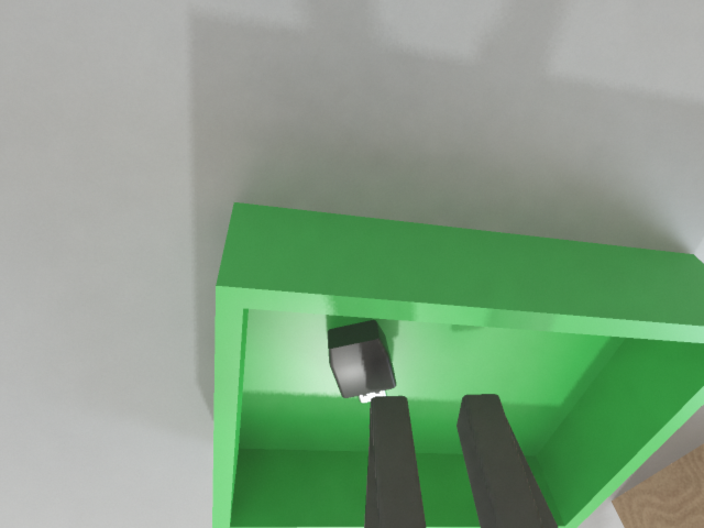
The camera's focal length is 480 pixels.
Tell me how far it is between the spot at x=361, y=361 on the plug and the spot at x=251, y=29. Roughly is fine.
approximately 8 centimetres
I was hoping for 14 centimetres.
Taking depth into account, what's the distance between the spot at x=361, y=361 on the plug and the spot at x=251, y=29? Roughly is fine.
approximately 8 centimetres
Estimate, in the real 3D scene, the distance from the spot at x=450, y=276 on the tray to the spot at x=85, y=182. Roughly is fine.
approximately 7 centimetres
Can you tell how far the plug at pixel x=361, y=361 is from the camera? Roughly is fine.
approximately 12 centimetres
